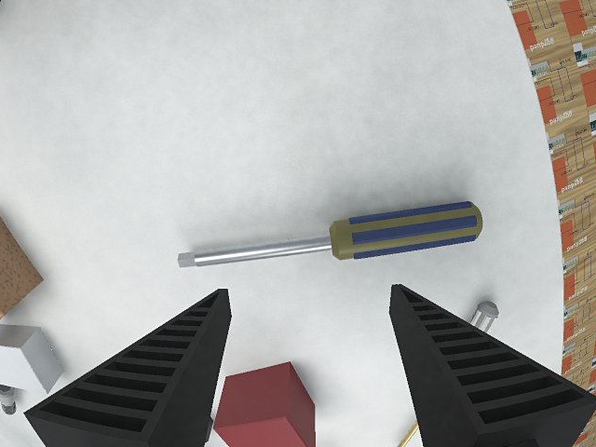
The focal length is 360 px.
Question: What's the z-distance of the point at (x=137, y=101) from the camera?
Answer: 16.3cm.

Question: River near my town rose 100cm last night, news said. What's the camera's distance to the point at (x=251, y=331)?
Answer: 21.1cm.

